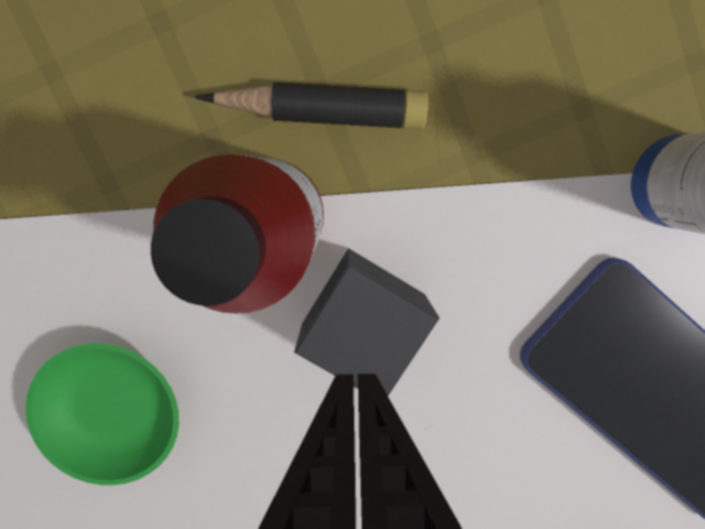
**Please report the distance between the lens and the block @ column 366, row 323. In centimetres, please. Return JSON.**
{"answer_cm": 22.8}

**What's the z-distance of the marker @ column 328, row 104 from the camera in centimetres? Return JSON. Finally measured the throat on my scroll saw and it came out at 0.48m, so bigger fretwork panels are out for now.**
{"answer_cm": 24.1}

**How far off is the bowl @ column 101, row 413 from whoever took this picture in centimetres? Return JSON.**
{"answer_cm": 28}

